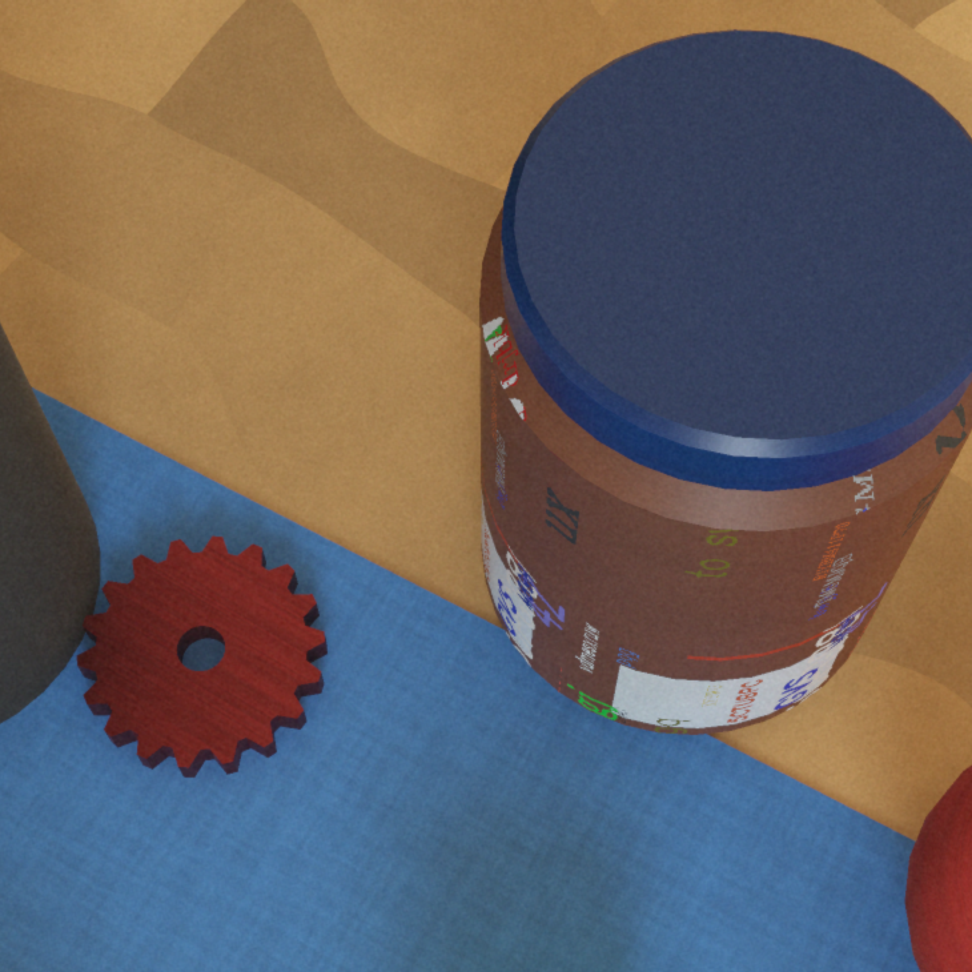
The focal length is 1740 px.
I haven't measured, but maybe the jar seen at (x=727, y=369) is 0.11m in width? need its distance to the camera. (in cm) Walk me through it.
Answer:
Actual span: about 8.1 cm
Endpoints: (480, 297), (954, 463)
Span in the image = sqrt((954 - 480)^2 + (463 - 297)^2) = 502 px
Distance from the camera = focal length * actual span / span in the image = 1740 * 8.1 / 502 = 28.1 cm
